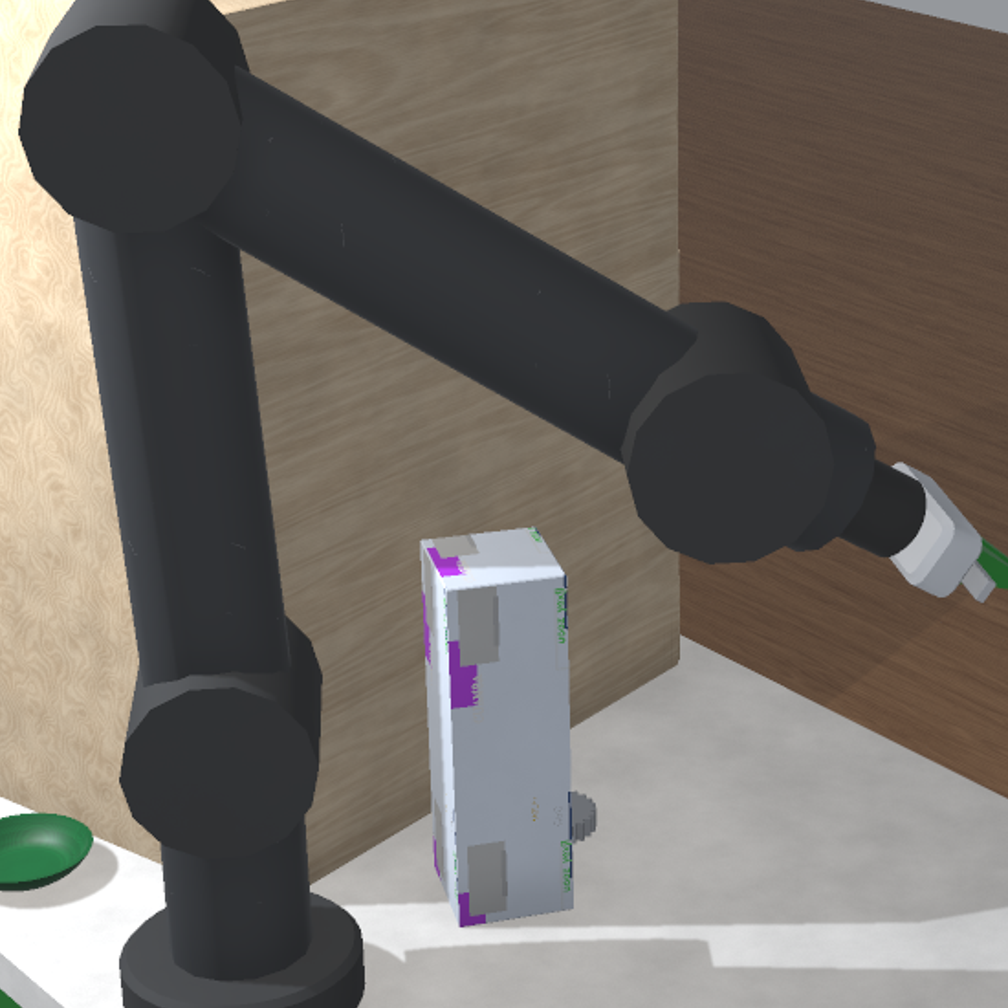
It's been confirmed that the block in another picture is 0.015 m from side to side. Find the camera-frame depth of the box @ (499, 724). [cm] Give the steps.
Actual size ≈ 22.2 cm
Edge pixels: (492, 531), (509, 920)
Size in pixels = √((509 − 492)² + (920 − 531)²) = 389 px
Focal length ≈ 2620 px
Distance = focal length × actual size / size in pixels = 2620 × 22.2 / 389 = 149.5 cm
